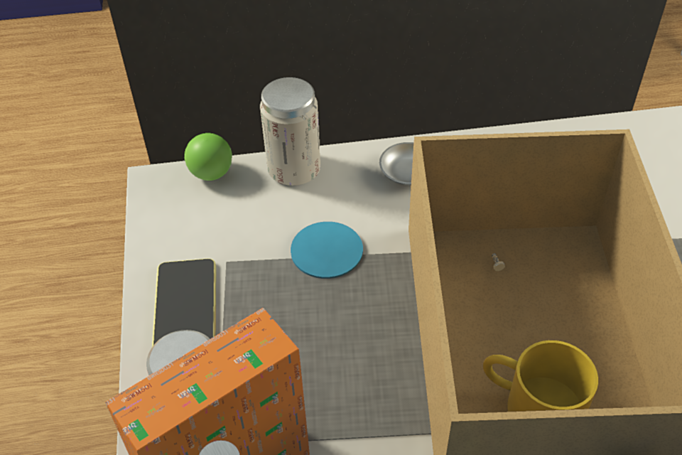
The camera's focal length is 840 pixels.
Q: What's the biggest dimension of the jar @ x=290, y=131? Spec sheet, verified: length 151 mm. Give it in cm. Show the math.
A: True size ≈ 15.1 cm, as given
No estimate is needed, so the answer is 15.1 cm.
